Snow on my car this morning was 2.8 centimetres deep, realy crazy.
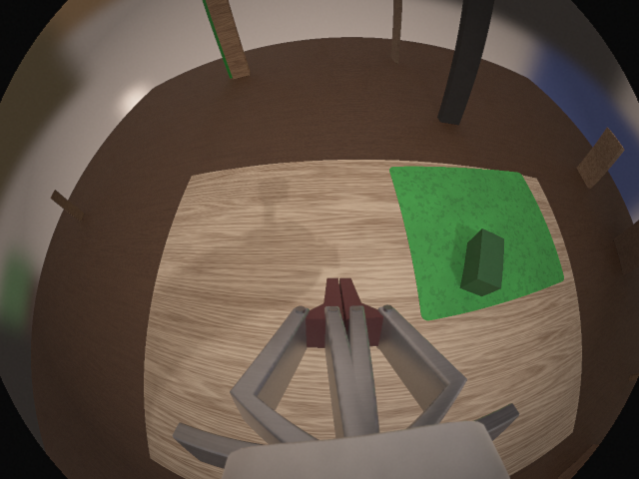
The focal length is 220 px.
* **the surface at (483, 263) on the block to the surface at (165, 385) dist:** 43 centimetres
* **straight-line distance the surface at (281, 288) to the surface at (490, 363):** 27.9 centimetres
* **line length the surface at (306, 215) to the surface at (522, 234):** 34.6 centimetres
